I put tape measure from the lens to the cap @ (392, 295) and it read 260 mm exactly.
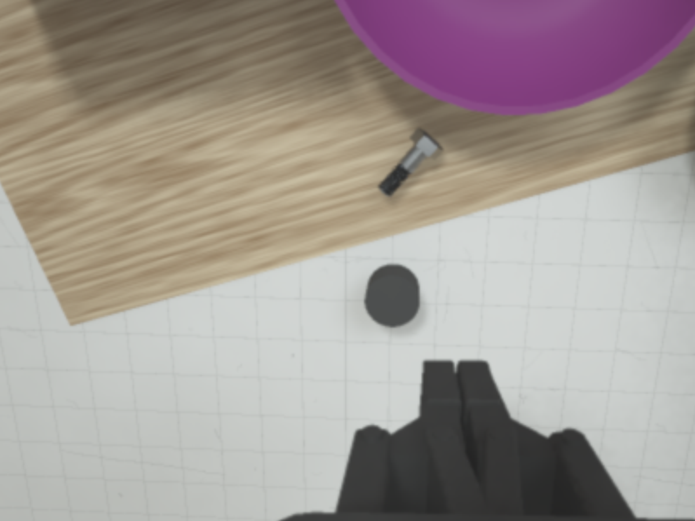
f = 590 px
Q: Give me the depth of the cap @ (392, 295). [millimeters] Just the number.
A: 260
